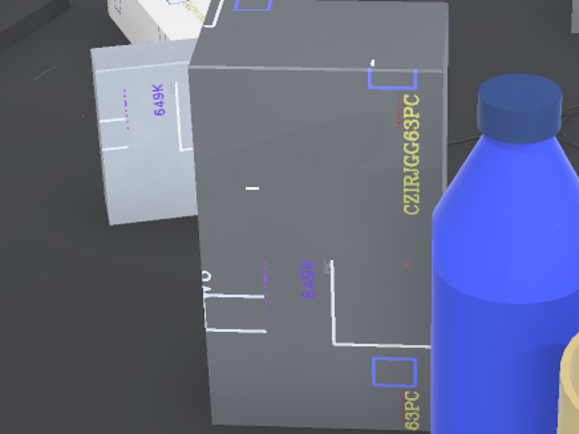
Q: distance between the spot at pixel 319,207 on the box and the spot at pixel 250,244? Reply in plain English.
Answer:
Roughly 3.3 cm.
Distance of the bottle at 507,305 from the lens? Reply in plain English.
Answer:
67.5 cm from the camera.
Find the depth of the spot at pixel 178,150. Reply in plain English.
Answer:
Depth: 92 cm.
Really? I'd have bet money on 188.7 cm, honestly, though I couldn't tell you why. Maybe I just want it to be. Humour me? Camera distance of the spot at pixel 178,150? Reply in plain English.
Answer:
The depth is 92 cm.
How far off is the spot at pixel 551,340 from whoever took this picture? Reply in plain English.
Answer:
About 68.4 cm from the camera.
